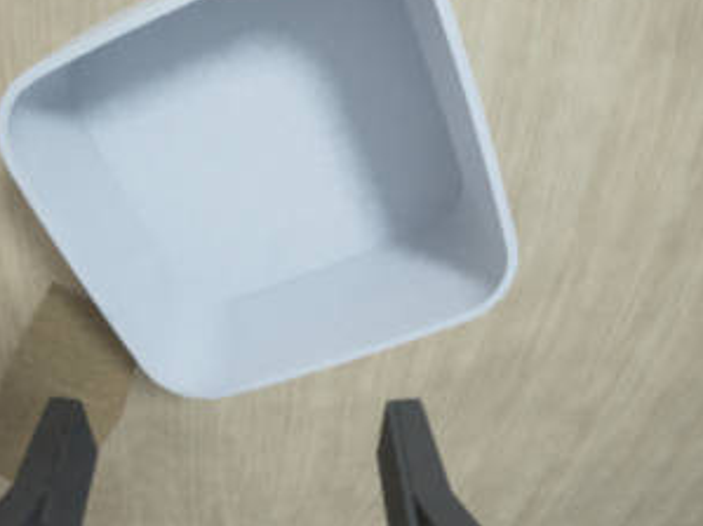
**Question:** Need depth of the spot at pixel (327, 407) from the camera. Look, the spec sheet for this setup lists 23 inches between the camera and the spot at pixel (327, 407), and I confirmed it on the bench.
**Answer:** 23 inches

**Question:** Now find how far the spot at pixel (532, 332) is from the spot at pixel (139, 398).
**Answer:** 15.2 inches

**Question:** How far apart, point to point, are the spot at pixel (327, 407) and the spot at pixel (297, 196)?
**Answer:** 9.3 inches

